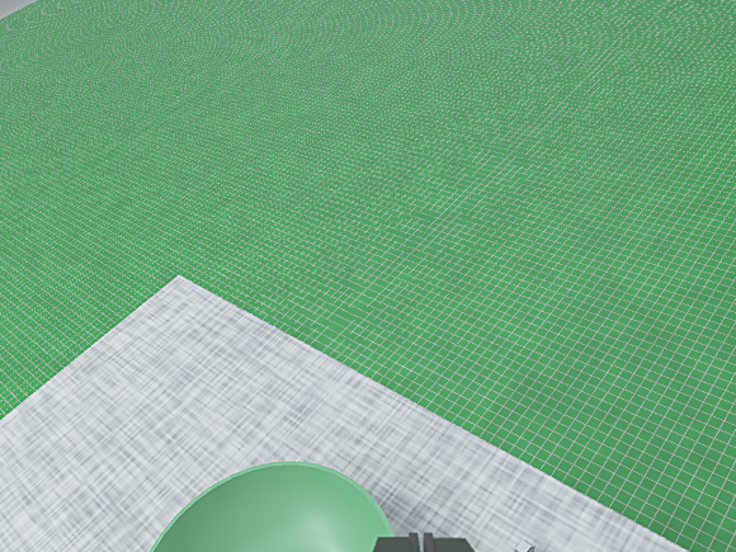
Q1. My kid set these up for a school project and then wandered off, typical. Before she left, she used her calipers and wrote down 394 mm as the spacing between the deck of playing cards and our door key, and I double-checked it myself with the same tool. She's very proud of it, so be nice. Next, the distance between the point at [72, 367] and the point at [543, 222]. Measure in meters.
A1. Roughly 1.175 meters.

